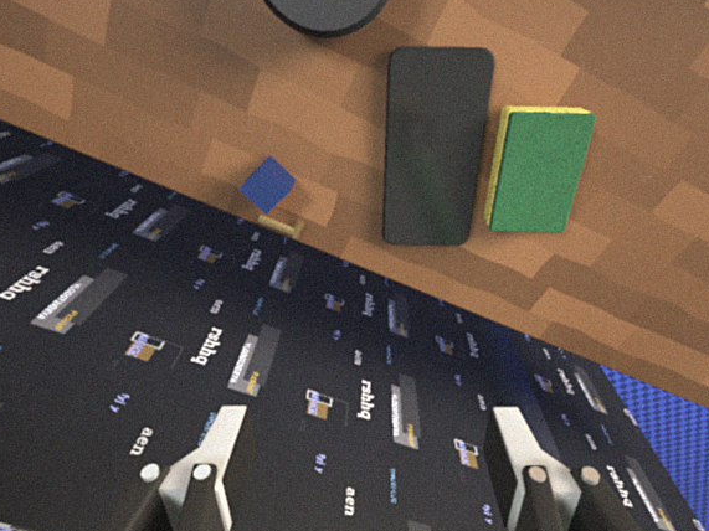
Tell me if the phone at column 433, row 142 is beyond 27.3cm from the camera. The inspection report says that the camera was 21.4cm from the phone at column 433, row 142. no
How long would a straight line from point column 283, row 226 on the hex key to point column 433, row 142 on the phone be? ~9.6cm
